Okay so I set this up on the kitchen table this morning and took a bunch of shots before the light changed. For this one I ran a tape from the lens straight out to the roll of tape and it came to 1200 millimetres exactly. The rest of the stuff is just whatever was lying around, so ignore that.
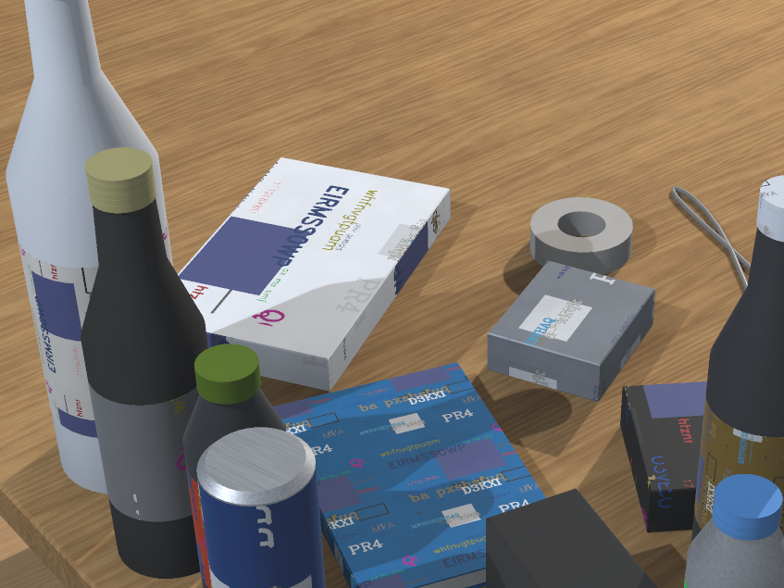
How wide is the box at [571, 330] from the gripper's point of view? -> around 83 millimetres
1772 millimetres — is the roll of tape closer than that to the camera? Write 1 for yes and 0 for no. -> 1
